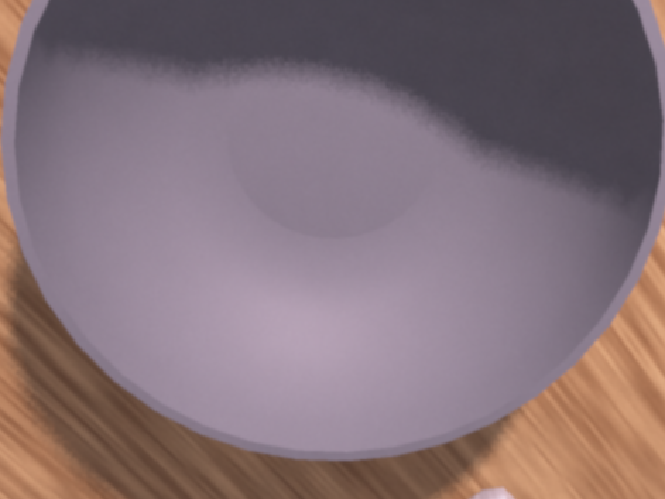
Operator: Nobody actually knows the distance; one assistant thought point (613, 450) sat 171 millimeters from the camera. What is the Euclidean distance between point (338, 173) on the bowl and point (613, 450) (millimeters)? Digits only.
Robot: 141
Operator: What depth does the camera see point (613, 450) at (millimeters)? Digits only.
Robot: 281
